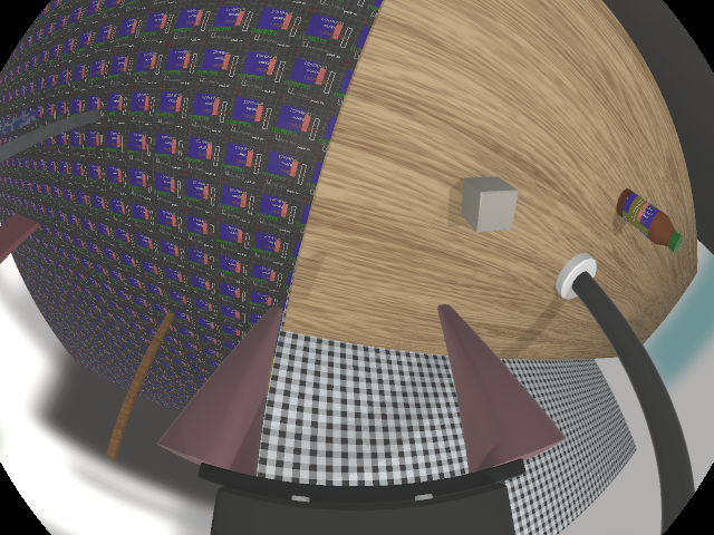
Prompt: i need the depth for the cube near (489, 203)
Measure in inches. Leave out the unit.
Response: 8.2

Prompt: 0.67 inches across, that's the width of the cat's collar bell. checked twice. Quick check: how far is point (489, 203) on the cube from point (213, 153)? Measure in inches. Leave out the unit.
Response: 45.6

